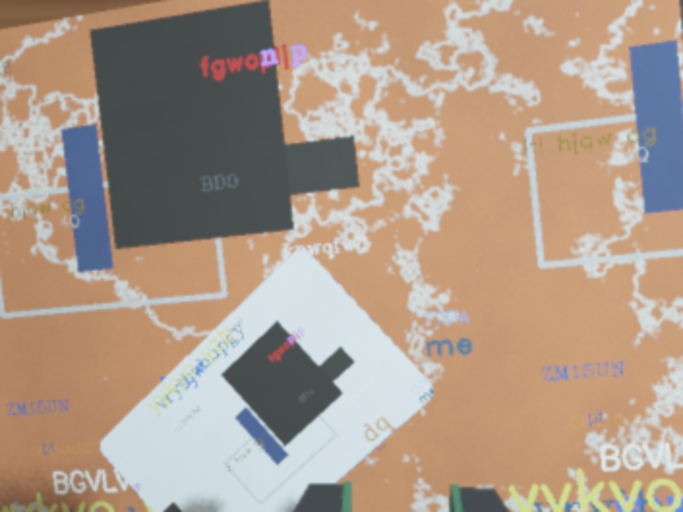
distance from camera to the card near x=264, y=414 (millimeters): 207
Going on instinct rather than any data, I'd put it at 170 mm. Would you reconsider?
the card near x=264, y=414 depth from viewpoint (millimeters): 207
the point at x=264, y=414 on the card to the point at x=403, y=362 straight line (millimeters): 42
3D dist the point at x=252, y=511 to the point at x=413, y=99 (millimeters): 122
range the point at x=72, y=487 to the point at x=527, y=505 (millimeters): 131
